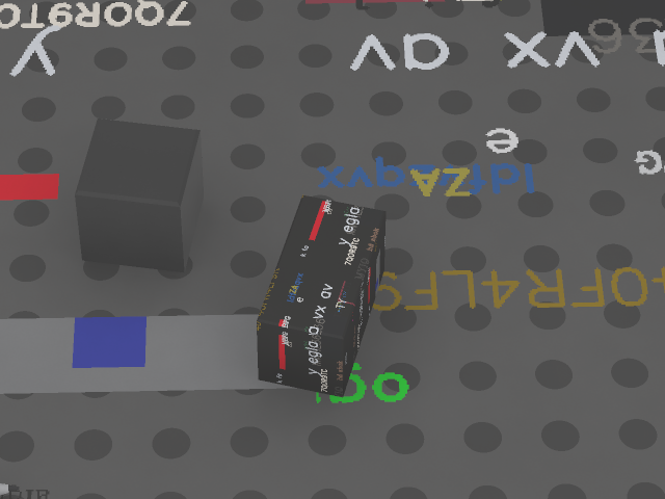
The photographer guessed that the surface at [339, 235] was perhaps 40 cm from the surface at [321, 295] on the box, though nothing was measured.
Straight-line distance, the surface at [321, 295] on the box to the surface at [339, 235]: 3.2 cm.
